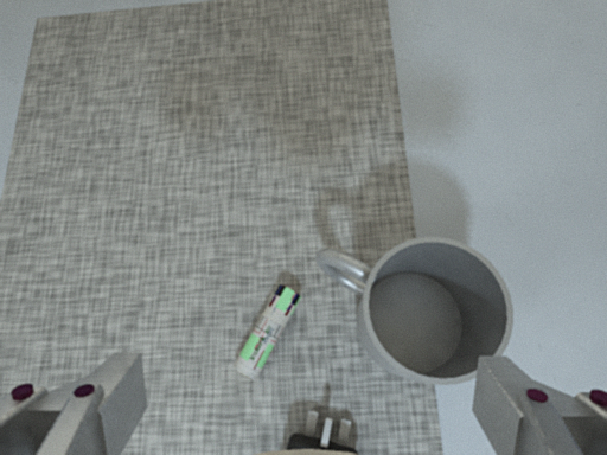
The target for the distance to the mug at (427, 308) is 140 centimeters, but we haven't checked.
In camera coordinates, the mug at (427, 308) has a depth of 29.6 centimeters.
